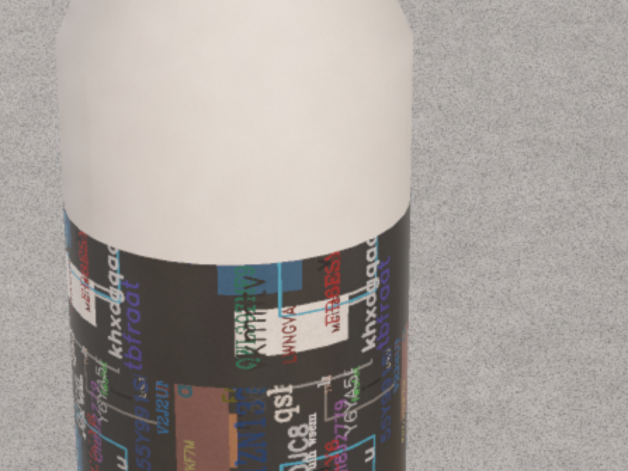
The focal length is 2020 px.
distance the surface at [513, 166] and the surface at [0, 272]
875mm
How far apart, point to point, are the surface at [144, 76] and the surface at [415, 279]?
2484mm
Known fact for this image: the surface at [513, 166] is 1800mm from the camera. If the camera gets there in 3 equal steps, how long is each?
600mm
